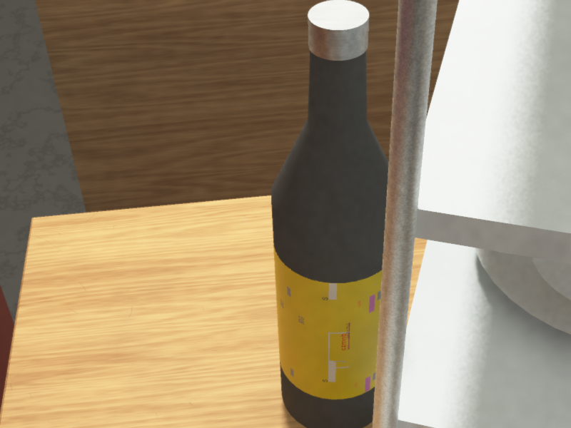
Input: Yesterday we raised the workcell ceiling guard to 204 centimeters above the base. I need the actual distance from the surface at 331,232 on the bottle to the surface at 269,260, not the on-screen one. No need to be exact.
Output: 26 centimeters
